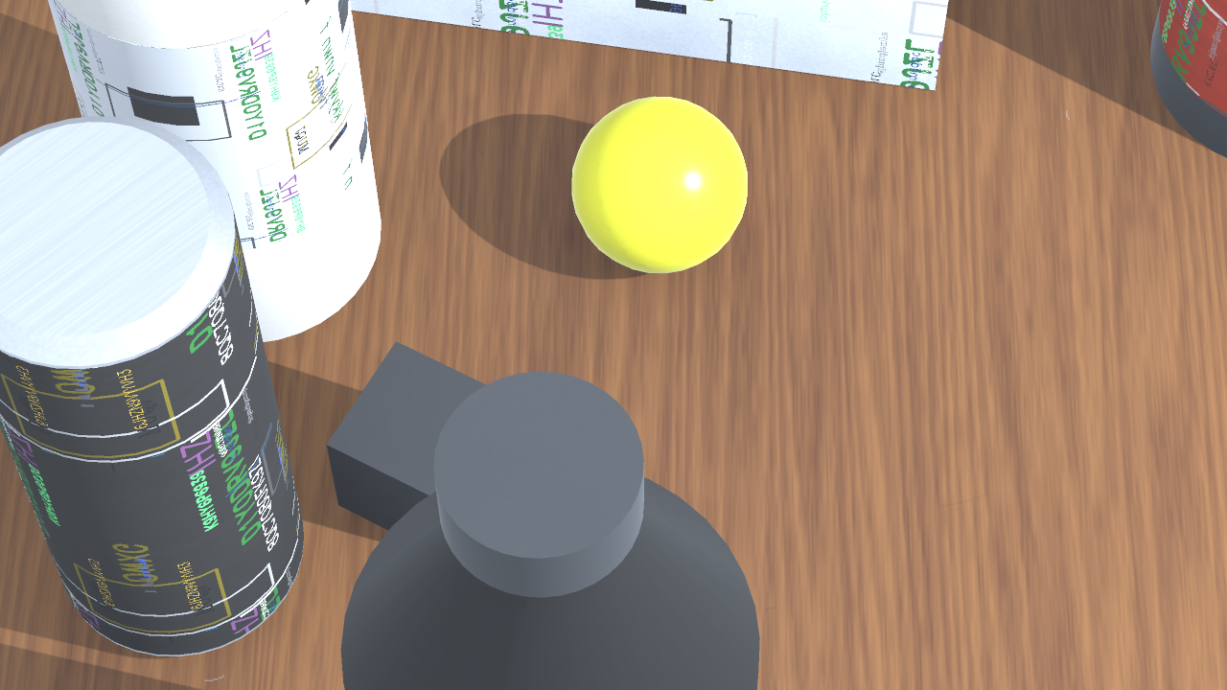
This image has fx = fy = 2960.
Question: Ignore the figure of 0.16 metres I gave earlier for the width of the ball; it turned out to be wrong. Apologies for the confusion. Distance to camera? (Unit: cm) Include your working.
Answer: True span ≈ 3.9 cm
Edges: (571, 184), (747, 184)
Span in pixels = 747 - 571 = 176 px
Depth = focal length · true span / span in pixels = 2960 · 3.9 / 176 = 65.6 cm
